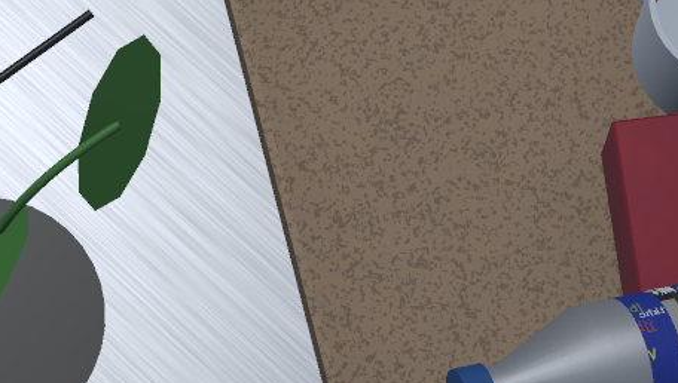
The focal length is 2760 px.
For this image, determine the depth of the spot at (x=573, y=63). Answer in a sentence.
The camera depth at the spot at (x=573, y=63) is 1355 millimeters.
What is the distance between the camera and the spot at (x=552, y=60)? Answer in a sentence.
The z-distance from the camera to the spot at (x=552, y=60) is 1355 millimeters.
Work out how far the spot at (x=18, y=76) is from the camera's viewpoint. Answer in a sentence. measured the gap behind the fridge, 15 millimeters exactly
The distance from the camera to the spot at (x=18, y=76) is 1357 millimeters.
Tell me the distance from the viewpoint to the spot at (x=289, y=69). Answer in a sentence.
In camera coordinates, the spot at (x=289, y=69) has a depth of 1355 millimeters.
